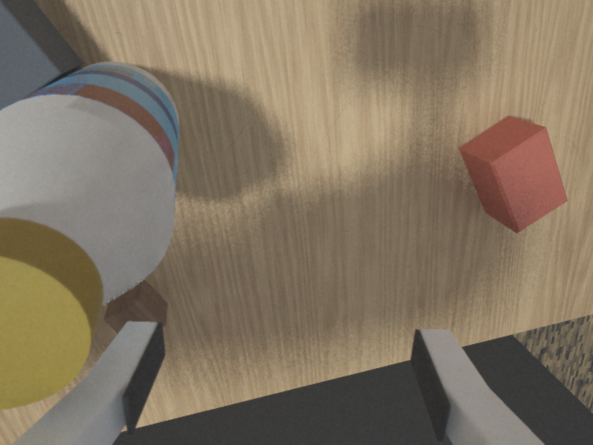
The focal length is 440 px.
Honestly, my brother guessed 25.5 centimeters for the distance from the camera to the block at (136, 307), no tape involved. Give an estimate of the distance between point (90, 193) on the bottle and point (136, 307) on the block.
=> 15.1 centimeters
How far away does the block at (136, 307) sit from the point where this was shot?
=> 22.8 centimeters
